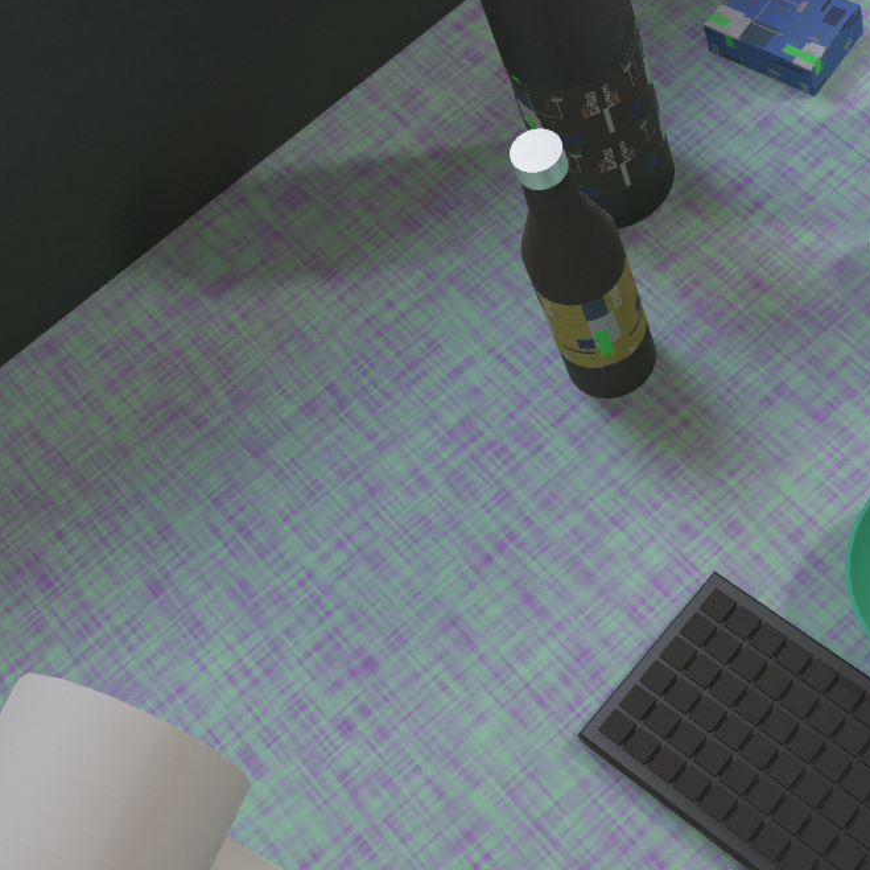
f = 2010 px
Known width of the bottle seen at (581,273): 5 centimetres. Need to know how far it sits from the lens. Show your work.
Actual size ≈ 5.0 cm (given)
Edge pixels: (531, 278), (623, 247)
Size in pixels = √((623 - 531)² + (278 - 247)²) = 97 px
Distance = focal length · actual size / size in pixels = 2010 · 5.0 / 97 = 103.6 cm
